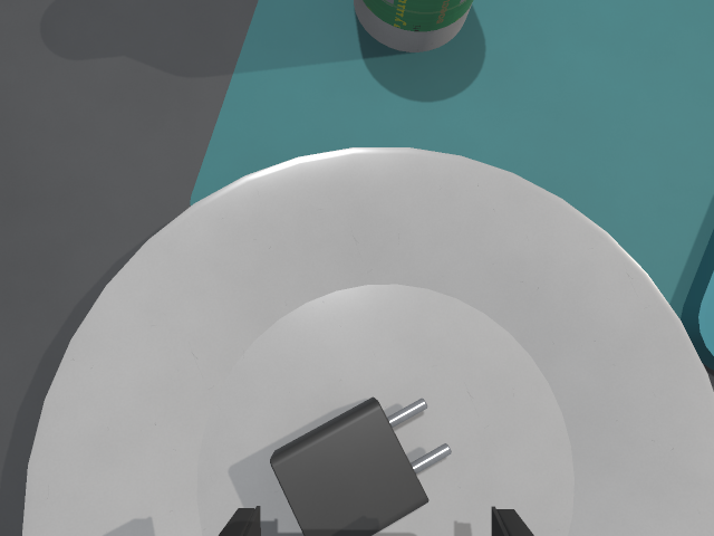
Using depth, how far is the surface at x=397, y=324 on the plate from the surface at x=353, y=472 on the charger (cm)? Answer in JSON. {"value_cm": 6.1}
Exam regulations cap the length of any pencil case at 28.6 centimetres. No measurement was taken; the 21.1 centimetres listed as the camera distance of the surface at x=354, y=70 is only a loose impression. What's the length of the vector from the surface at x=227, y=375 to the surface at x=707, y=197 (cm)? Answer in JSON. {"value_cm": 23.2}
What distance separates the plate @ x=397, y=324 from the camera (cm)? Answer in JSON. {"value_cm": 20.3}
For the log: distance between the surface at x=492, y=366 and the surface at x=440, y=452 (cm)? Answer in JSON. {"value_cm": 4.3}
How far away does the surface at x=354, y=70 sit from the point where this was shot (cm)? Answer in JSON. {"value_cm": 22.7}
